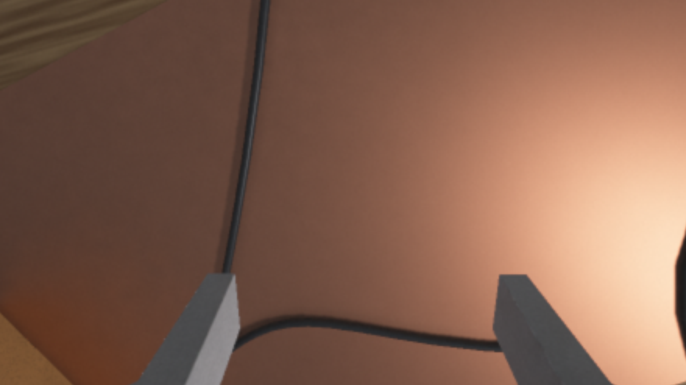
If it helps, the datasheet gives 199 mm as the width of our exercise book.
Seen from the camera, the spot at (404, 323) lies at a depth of 348 mm.
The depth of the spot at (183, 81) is 286 mm.
